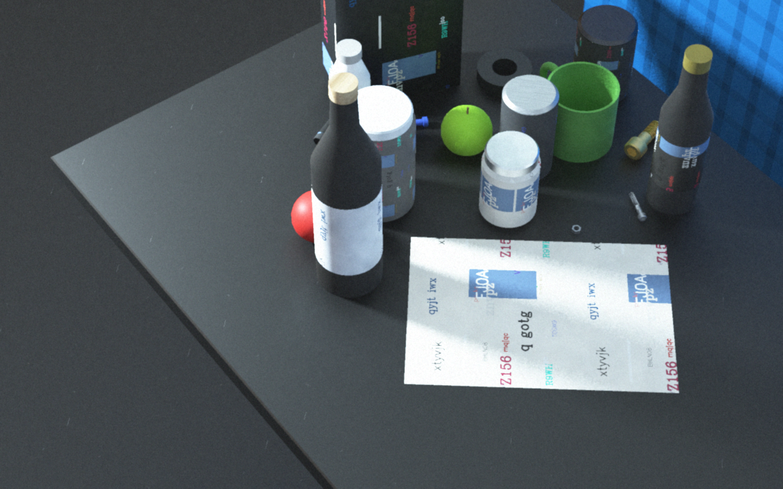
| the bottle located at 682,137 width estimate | 0.06 m |
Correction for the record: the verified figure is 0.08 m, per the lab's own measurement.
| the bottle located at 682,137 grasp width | 0.08 m |
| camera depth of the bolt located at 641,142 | 2.69 m |
